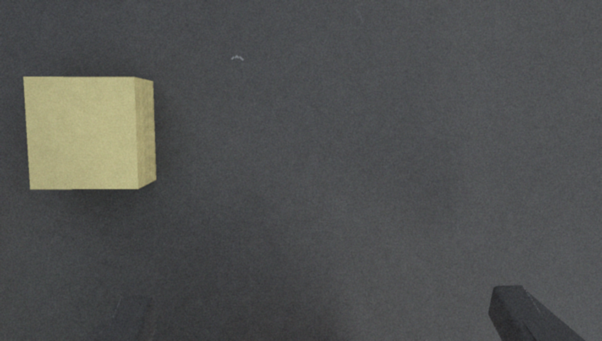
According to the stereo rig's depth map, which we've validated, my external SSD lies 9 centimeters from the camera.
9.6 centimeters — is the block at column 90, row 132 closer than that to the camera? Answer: No.
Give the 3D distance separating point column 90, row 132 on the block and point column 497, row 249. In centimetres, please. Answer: About 10.5 centimeters.
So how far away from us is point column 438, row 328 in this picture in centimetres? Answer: About 13.7 centimeters.
